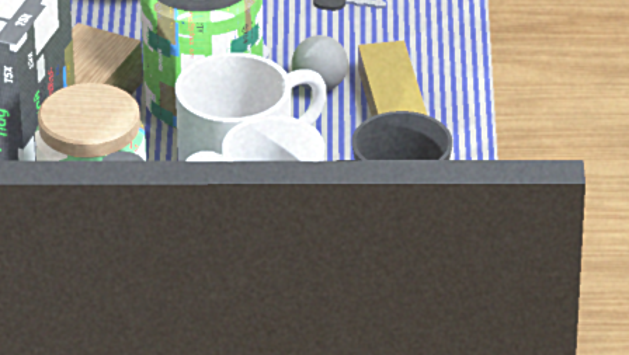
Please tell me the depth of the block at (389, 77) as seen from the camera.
2.59 m
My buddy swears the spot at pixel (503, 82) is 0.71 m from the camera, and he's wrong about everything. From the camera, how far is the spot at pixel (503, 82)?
4.03 m
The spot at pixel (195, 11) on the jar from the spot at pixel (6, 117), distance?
0.16 m
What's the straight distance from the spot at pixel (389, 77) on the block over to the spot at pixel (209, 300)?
0.77 m
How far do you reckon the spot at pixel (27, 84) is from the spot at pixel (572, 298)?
0.7 m
